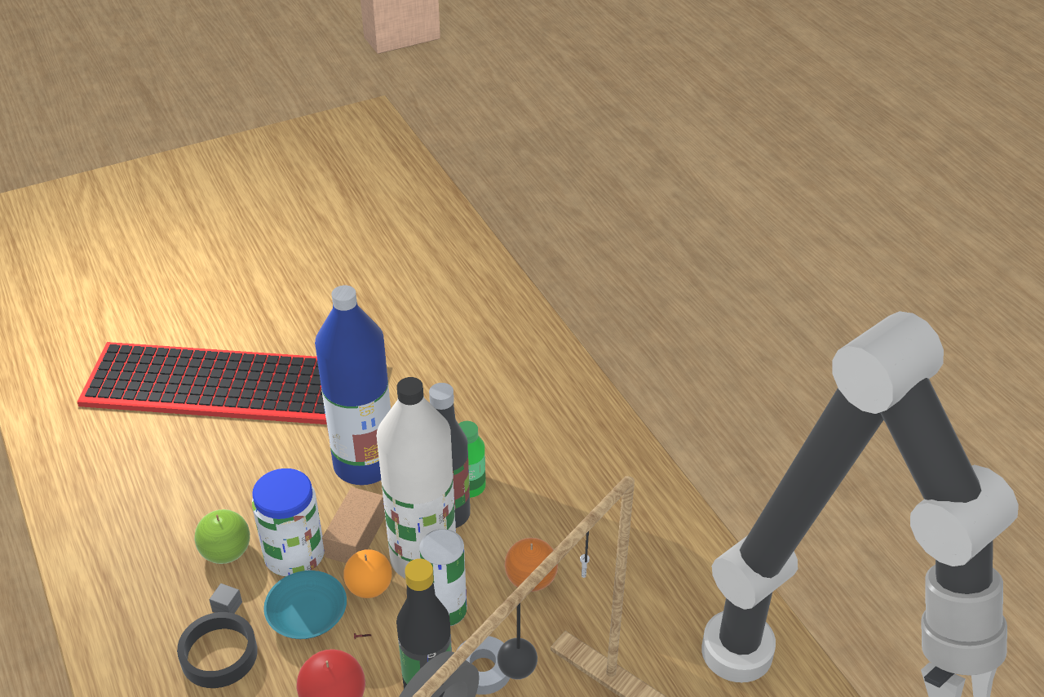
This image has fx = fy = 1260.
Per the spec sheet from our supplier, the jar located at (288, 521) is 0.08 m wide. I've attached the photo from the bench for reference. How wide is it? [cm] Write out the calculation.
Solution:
Actual size = 8.0 cm (as stated)
No estimate is needed, so the answer is 8.0 cm.
